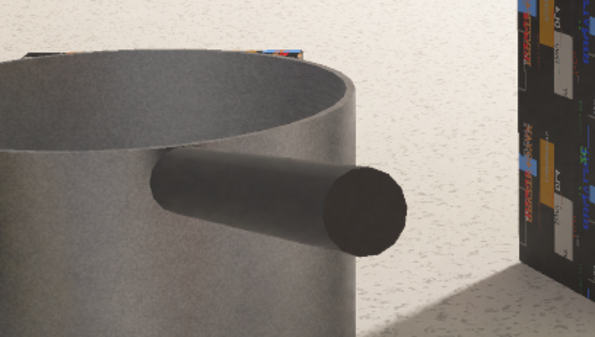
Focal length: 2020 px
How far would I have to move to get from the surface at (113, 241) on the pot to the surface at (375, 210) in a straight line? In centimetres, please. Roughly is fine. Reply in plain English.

It comes to 18 centimeters.

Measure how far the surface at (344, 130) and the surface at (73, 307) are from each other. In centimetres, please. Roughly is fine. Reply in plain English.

It's about 11 centimeters.

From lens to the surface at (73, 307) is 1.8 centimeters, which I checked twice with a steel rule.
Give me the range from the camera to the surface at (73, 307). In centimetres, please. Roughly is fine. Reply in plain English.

That 1.8 centimeters doesn't fit this picture. I'd estimate 66 centimeters.

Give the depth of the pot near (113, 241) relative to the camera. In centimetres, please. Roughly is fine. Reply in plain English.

Approximately 65 centimeters.

